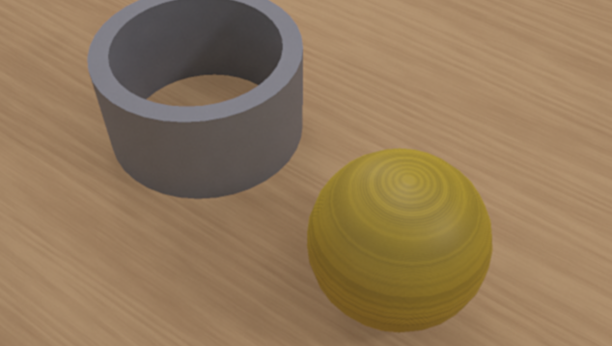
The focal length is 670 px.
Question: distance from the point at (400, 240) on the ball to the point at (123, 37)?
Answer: It comes to 170mm.

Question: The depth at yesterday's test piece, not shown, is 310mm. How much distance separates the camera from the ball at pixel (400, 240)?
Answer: Approximately 213mm.

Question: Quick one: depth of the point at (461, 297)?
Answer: It's about 224mm away.

